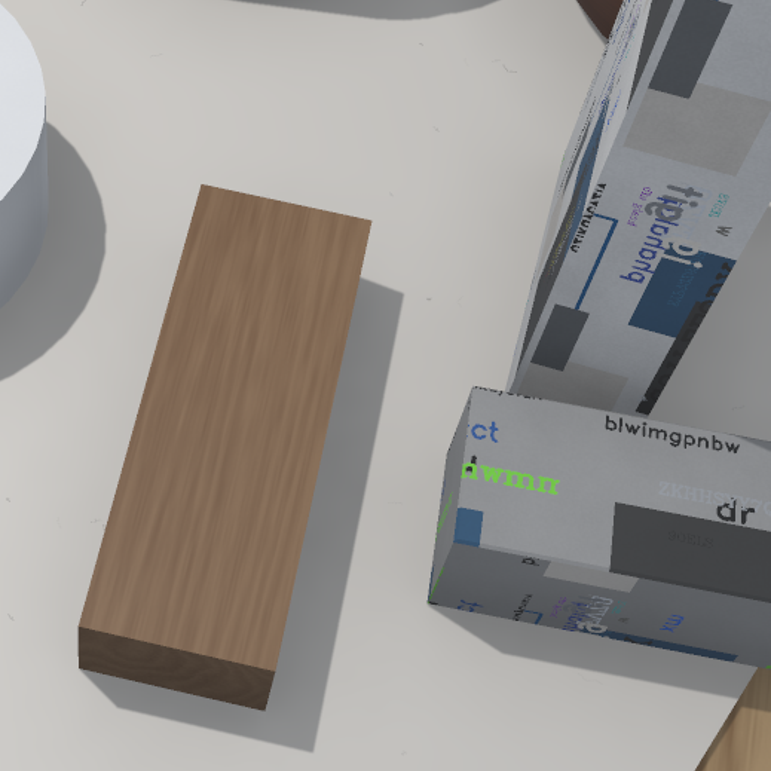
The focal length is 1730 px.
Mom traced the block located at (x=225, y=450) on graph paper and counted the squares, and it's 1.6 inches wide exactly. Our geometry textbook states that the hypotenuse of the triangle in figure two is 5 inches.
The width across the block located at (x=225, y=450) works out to 1.6 inches.
